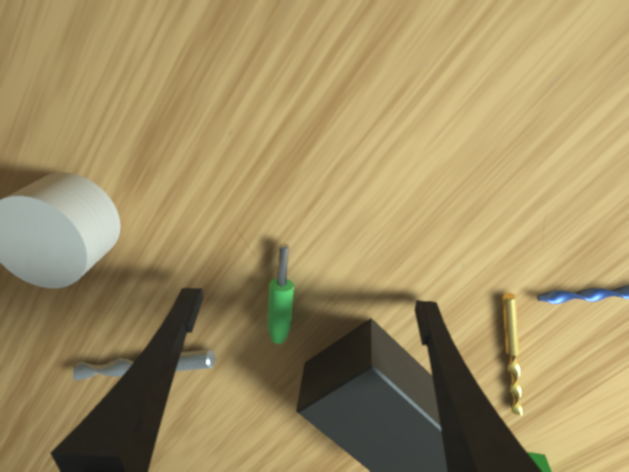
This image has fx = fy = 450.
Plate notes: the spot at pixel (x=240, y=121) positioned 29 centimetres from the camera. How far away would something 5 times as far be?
145 centimetres
